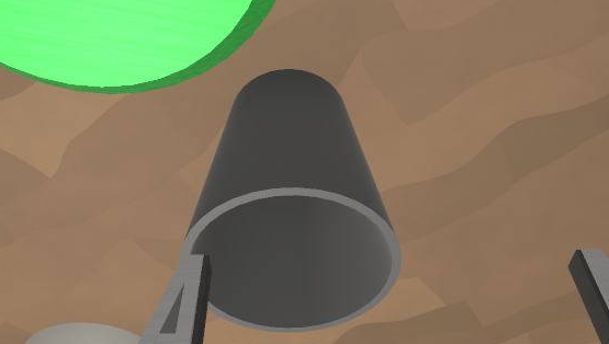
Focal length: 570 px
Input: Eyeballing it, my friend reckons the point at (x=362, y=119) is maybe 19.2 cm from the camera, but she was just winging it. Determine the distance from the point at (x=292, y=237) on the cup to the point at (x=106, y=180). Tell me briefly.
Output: Around 9.8 cm, point to point.
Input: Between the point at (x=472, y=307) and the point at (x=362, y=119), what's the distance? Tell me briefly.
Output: roughly 15.8 cm
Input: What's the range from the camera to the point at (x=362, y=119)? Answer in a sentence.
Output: I'd estimate 25.2 cm.
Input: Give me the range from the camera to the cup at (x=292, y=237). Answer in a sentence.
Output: The cup at (x=292, y=237) sits about 23.5 cm away.
